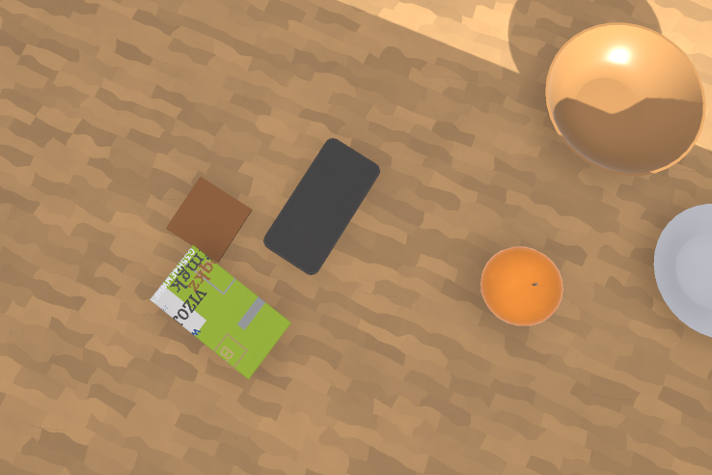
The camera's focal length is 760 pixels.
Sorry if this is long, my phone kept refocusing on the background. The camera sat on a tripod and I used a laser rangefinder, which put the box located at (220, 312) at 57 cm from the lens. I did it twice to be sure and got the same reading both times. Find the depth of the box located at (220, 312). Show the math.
Depth = 57.0 cm (as stated)
There's nothing to calculate: the depth is 57.0 cm.
